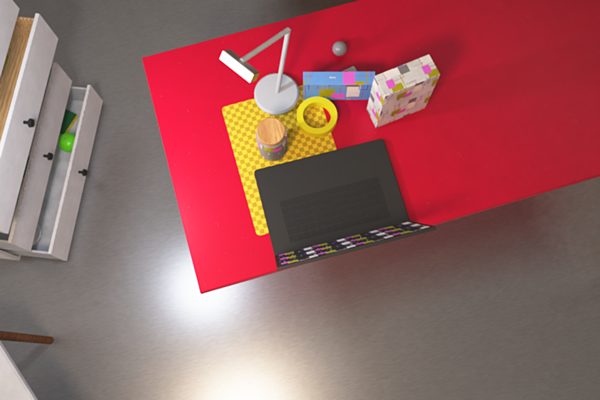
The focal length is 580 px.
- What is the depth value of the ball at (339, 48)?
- ~159 centimeters
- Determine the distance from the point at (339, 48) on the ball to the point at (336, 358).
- ~112 centimeters
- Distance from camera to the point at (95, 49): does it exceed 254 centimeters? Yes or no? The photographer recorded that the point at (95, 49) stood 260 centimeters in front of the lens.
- yes
